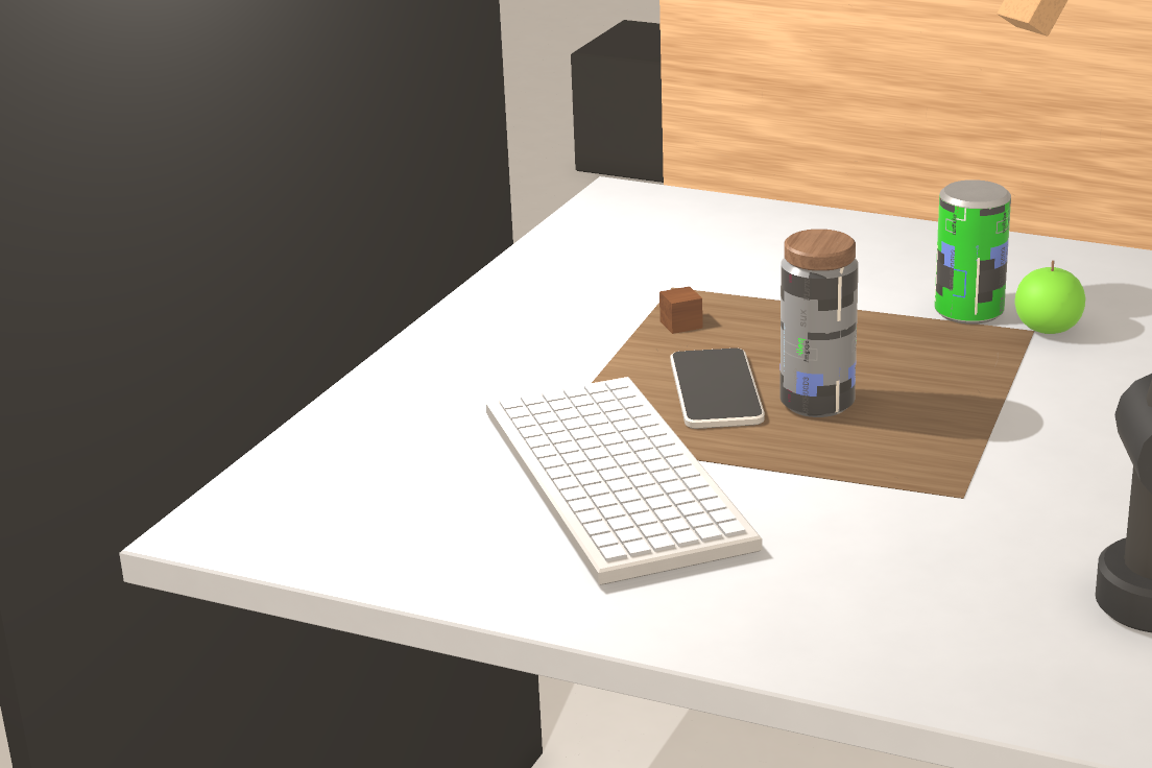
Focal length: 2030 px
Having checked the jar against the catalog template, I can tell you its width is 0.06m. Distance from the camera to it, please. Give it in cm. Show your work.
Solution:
Real size: about 6.0 cm (your figure)
Edges: (781, 322), (856, 322)
Size in pixels = 856 - 781 = 75 px
Distance from the camera = focal length * real size / size in pixels = 2030 * 6.0 / 75 = 162.4 cm
